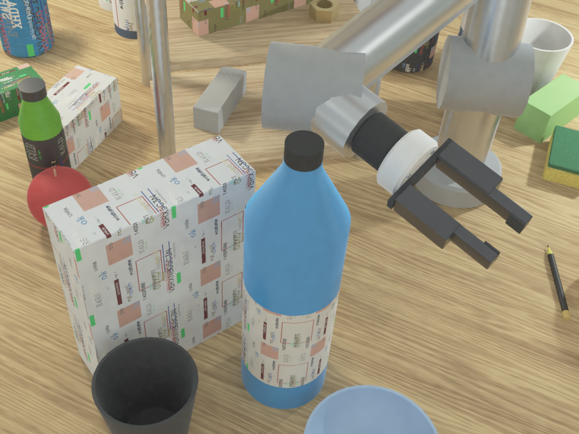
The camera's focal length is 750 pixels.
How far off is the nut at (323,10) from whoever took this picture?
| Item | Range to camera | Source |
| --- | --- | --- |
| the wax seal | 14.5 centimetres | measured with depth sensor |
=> 91.8 centimetres
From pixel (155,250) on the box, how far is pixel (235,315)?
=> 17.9 centimetres
